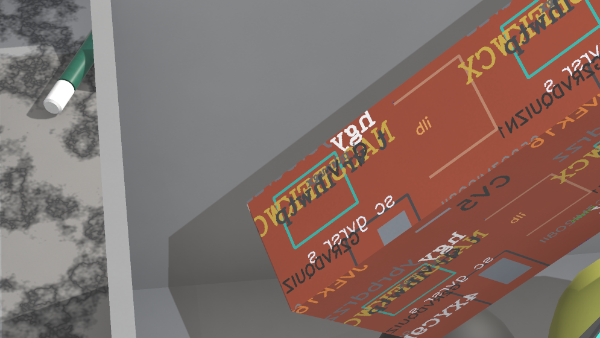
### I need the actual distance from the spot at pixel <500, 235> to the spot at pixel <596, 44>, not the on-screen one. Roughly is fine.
8 centimeters

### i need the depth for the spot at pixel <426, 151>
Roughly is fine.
49 centimeters

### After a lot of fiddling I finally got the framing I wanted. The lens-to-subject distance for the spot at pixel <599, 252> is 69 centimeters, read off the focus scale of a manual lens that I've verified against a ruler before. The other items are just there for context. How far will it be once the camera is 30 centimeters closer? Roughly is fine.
39 centimeters

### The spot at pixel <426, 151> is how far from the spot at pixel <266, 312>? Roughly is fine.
20 centimeters

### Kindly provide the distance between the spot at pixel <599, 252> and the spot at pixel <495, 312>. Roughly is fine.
6 centimeters

